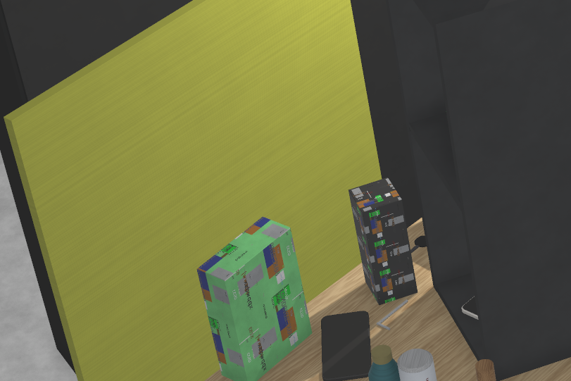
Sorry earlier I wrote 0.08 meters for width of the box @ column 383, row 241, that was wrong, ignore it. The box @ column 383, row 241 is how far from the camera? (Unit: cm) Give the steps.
Physical size ≈ 8.0 cm
Opposite edges: (359, 245), (407, 236)
Apparent size = √((407 - 359)² + (245 - 236)²) = 49 px
Focal length ≈ 2240 px
Depth = focal length · physical size / apparent size = 2240 · 8.0 / 49 = 365.7 cm
